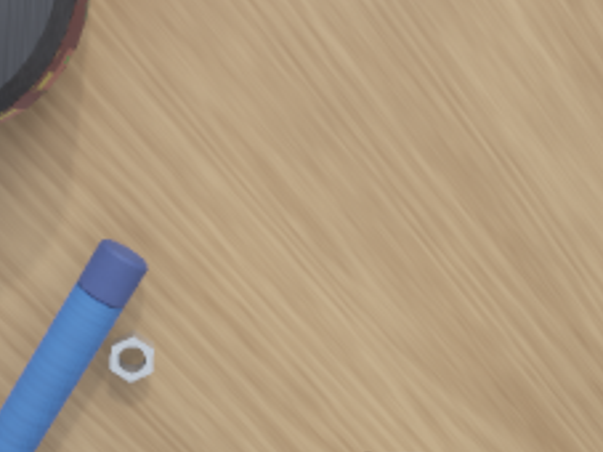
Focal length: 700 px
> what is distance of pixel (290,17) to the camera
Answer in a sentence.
The camera is separated from pixel (290,17) by 0.202 m.
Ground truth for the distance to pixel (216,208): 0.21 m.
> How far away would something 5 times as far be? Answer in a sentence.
Going by the figure you gave, it's 1.05 m.
